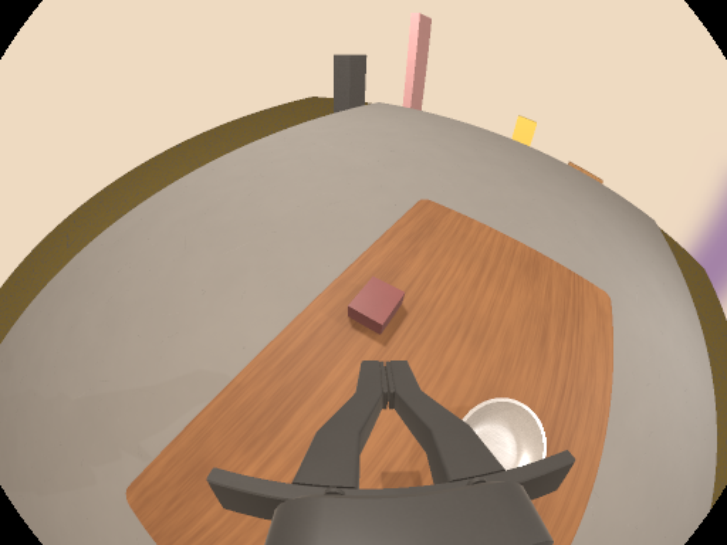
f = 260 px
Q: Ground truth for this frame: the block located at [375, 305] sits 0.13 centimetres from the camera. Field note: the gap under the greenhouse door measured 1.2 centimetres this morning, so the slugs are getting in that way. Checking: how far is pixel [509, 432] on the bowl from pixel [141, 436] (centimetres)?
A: 31.1 centimetres.
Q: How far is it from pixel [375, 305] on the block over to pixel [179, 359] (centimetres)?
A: 19.3 centimetres.
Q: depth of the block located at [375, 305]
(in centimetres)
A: About 22.5 centimetres, going by the photo. Is 0.13 centimetres a typo?
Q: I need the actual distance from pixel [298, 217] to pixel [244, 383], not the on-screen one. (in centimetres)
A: 22.4 centimetres.
